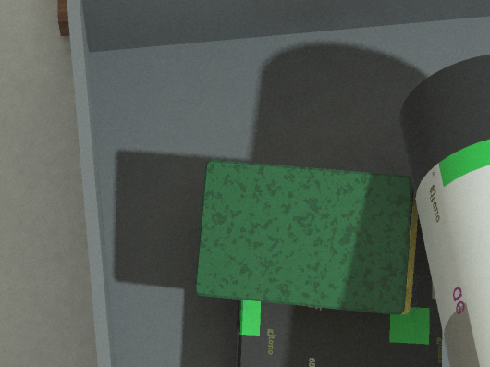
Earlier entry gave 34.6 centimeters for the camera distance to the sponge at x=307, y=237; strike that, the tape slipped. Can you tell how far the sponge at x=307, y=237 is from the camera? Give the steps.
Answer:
Actual span ≈ 5.8 cm
Endpoints: (302, 305), (313, 168)
Apparent span = √((313 - 302)² + (305 - 168)²) = 137 px
Focal length ≈ 1970 px
Depth = focal length · actual span / apparent span = 1970 · 5.8 / 137 = 83.4 cm
